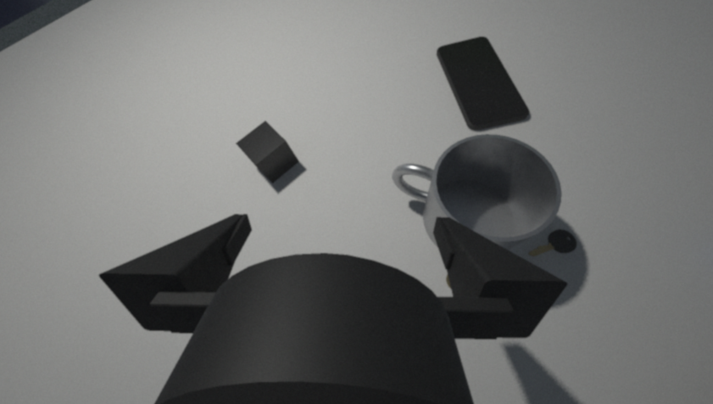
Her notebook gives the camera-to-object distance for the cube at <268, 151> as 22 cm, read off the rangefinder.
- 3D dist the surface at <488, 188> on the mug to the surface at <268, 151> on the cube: 18.8 cm.
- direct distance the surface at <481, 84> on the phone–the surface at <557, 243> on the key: 15.9 cm.
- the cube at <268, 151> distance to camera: 22 cm.
